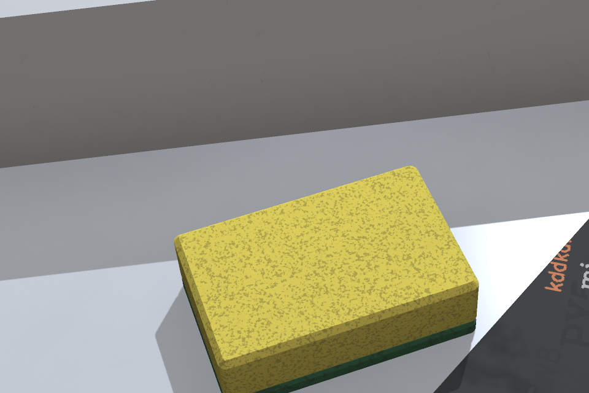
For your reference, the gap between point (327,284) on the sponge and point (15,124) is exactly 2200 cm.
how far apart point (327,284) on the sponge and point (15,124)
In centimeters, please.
It looks closer to 14.3 cm, so I'd double-check that 2200 cm.
